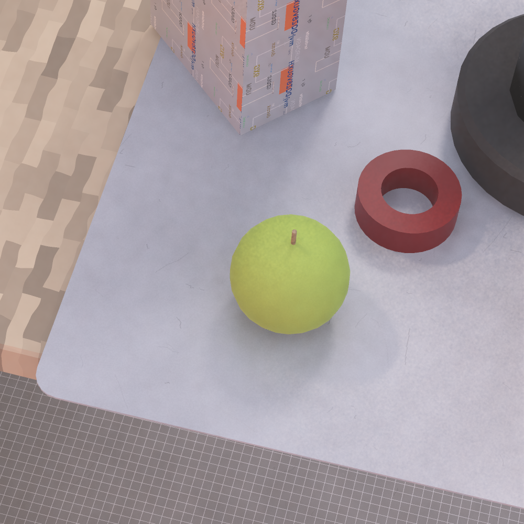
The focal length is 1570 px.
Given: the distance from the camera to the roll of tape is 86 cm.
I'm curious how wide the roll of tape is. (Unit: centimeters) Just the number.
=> 5.7
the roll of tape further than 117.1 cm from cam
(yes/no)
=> No
